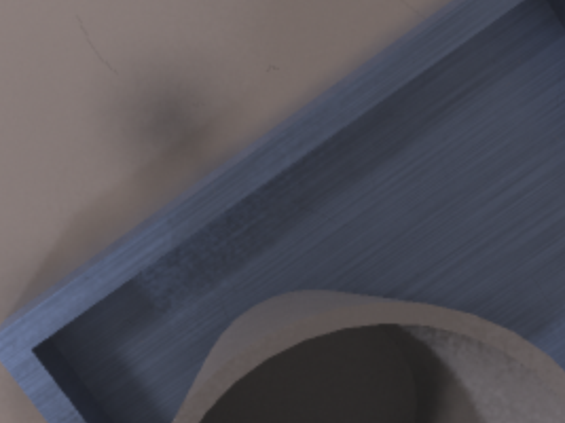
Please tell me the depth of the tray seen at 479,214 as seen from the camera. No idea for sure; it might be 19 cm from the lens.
The depth is 22.4 cm.
